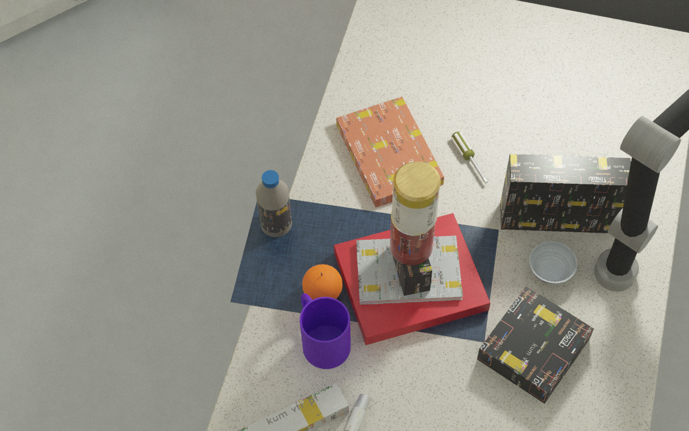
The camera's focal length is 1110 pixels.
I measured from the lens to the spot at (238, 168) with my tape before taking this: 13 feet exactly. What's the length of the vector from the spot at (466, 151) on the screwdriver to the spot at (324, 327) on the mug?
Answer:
Approximately 2 feet
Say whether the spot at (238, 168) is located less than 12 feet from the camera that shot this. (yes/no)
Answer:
No
